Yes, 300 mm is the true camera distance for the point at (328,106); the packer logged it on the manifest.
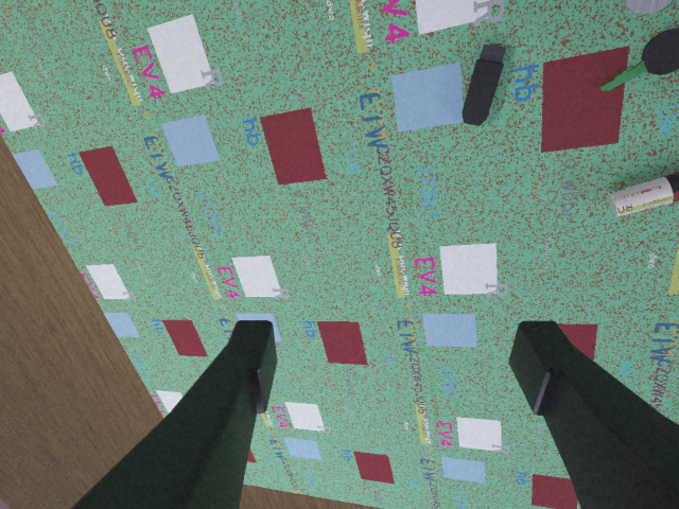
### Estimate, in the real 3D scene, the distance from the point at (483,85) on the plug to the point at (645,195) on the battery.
Roughly 129 mm

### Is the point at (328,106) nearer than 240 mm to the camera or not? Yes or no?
No

